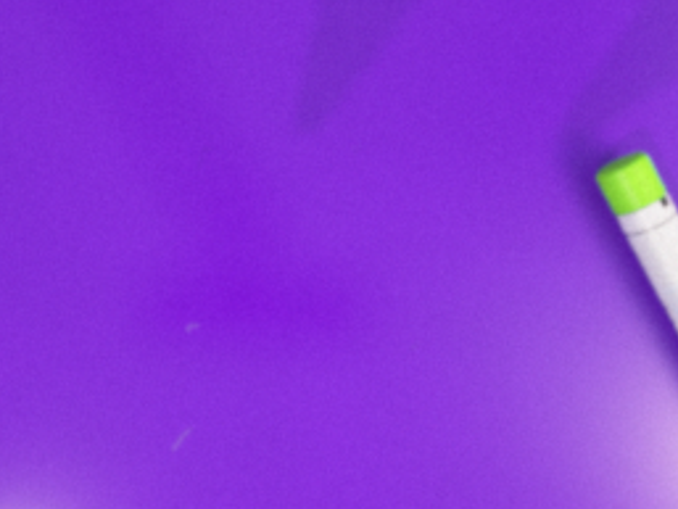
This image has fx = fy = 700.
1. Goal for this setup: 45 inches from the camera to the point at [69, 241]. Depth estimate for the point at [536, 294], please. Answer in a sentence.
The camera is separated from the point at [536, 294] by 10 inches.
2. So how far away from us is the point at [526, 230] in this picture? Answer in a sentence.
The scene depth at the point at [526, 230] is 9 inches.
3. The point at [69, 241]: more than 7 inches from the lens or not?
yes
